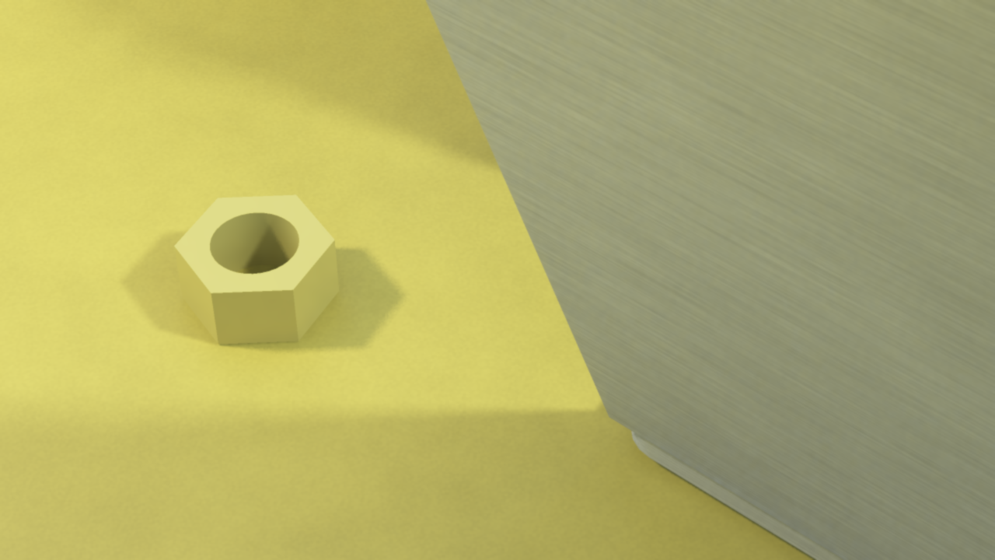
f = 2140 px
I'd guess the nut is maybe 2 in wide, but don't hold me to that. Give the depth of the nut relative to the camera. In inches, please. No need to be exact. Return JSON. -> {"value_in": 16}
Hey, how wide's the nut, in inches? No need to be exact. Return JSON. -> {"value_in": 1}
